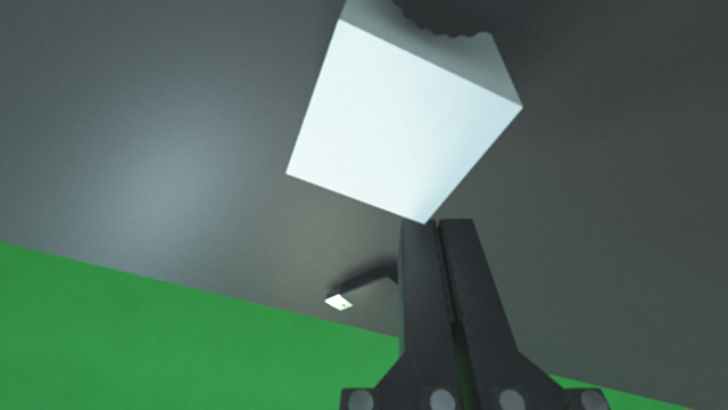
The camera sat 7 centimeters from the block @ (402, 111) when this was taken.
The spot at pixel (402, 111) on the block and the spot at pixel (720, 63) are 9 centimeters apart.
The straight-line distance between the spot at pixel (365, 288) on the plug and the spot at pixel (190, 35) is 12 centimeters.
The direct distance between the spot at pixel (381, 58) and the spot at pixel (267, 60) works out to 5 centimeters.
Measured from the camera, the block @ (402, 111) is 7 centimeters away.
